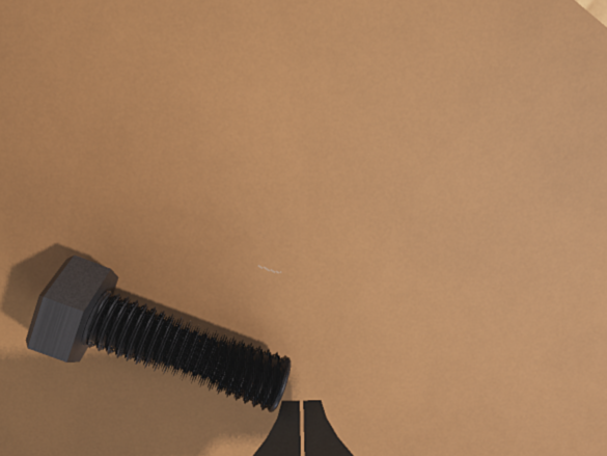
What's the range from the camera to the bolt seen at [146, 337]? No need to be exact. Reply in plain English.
About 9 centimetres.
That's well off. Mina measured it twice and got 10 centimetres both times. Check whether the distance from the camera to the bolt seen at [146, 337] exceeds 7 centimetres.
yep
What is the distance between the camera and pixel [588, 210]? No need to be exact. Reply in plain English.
The camera is 11 centimetres from pixel [588, 210].
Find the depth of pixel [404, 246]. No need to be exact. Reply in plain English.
It's 11 centimetres away.
